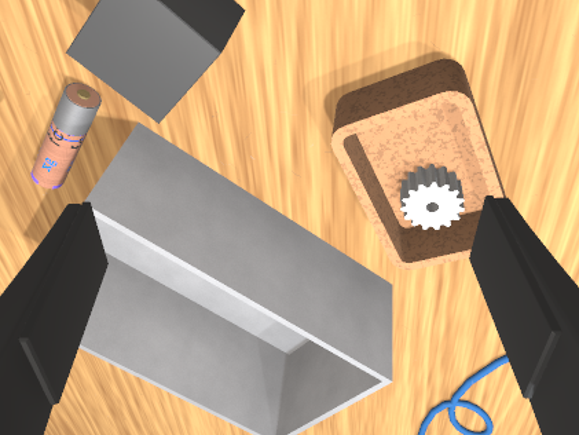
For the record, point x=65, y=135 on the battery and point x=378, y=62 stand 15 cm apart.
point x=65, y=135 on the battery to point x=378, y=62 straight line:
15 cm
